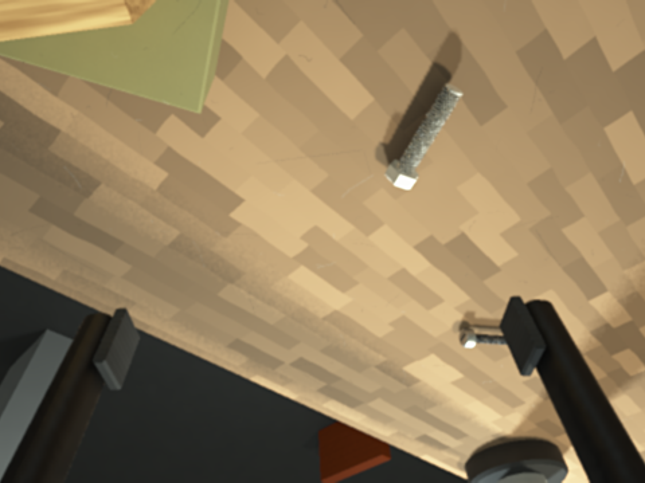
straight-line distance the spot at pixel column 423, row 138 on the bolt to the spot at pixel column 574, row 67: 6.2 cm.
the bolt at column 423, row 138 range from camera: 17 cm.
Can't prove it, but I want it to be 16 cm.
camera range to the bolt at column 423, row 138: 17 cm.
